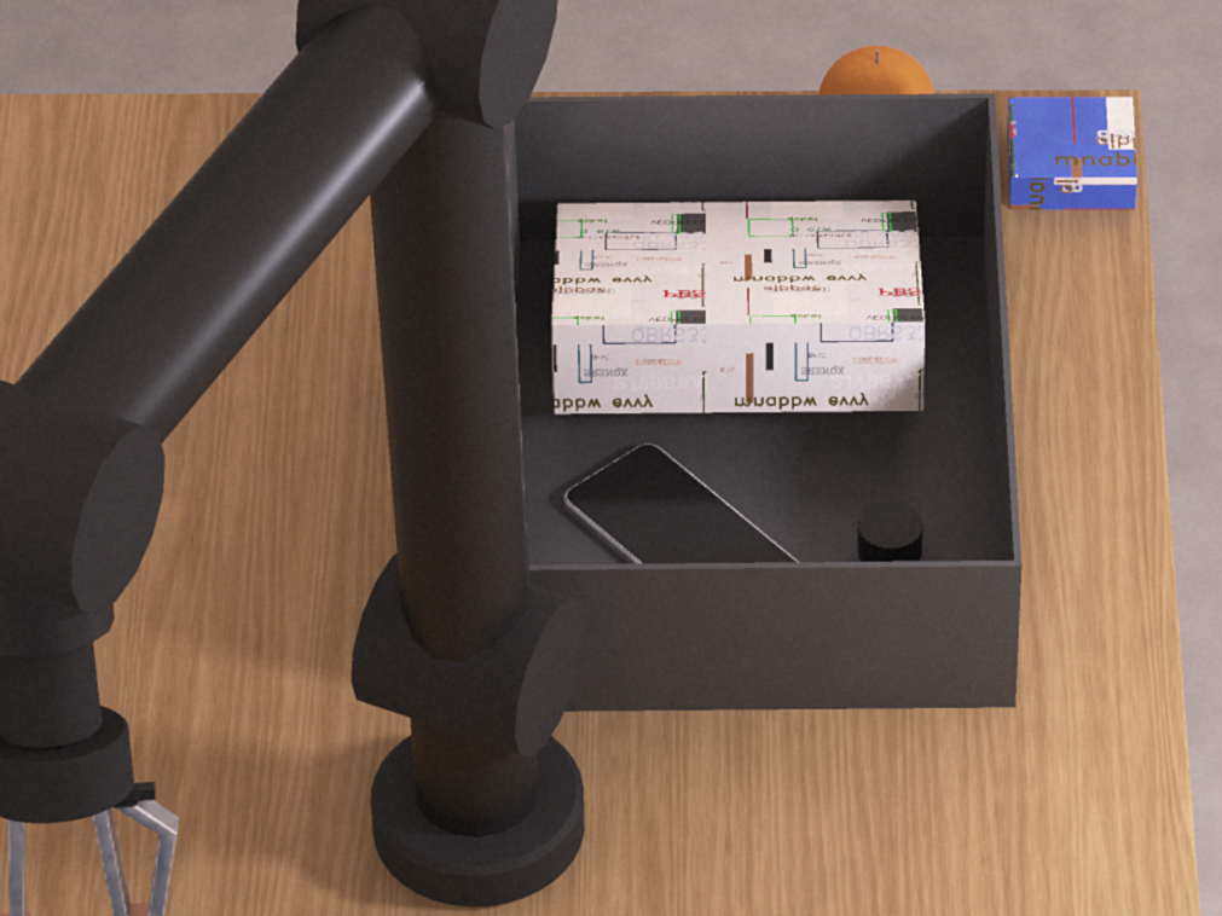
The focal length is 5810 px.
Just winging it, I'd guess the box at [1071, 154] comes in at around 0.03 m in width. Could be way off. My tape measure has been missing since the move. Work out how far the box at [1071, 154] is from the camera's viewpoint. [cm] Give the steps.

Physical span: about 8.0 cm
Opposite edges: (1008, 153), (1135, 153)
Apparent span = 1135 - 1008 = 127 px
Distance from the camera = focal length * physical span / apparent span = 5810 * 8.0 / 127 = 366.0 cm
